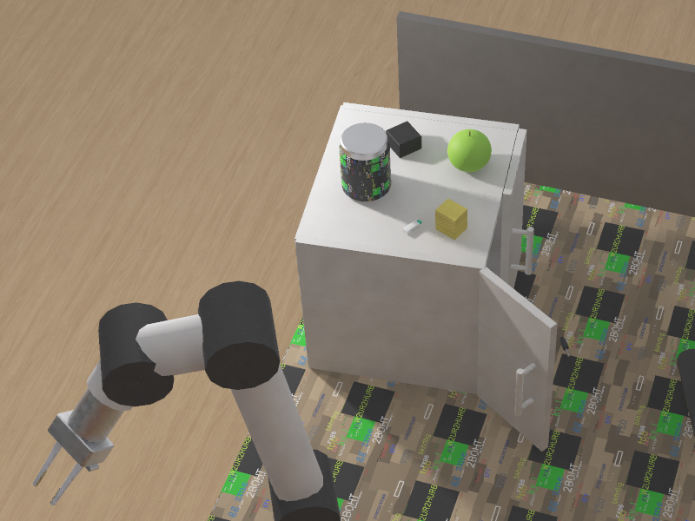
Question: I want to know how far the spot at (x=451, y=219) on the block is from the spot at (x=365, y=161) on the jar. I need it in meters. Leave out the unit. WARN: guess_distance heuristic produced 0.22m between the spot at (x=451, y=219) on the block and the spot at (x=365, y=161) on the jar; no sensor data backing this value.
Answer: 0.16

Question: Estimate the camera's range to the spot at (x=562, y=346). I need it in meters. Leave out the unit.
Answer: 2.77

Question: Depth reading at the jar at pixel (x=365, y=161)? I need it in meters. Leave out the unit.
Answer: 2.52

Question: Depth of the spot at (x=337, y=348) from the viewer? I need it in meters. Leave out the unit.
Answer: 2.72

